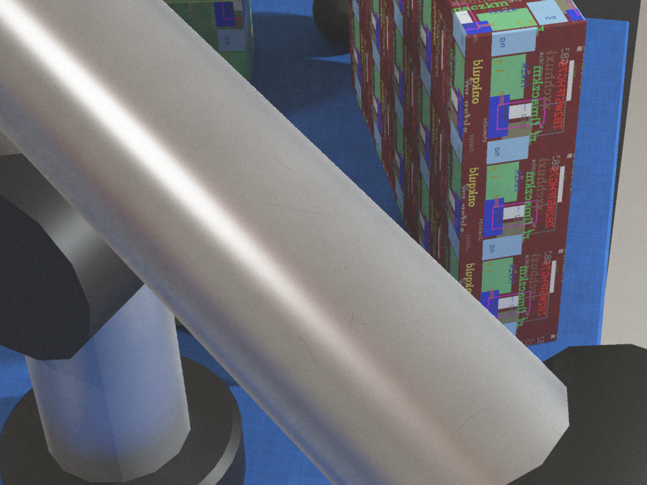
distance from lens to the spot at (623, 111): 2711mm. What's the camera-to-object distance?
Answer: 2711mm.
